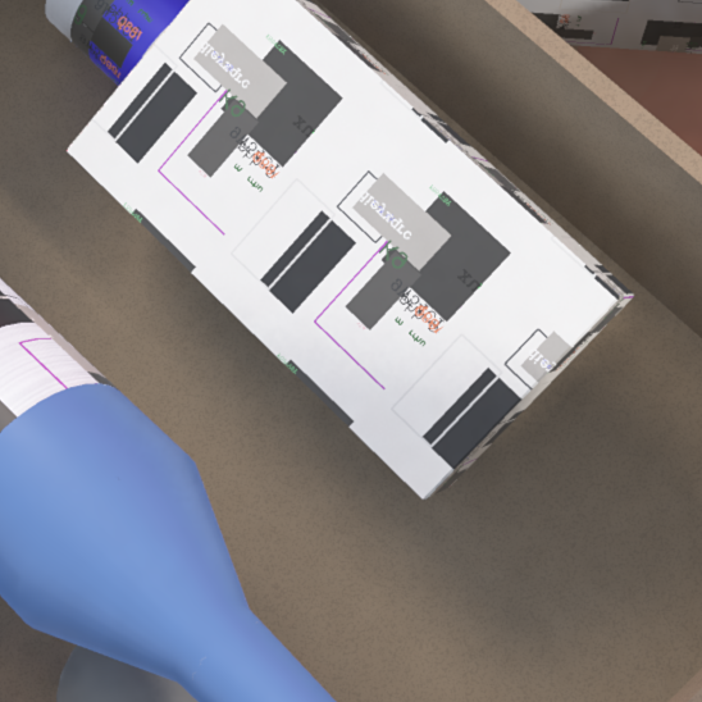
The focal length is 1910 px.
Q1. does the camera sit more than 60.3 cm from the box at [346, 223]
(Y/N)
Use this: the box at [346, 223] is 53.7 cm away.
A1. N

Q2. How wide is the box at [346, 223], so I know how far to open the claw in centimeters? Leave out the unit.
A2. 7.9

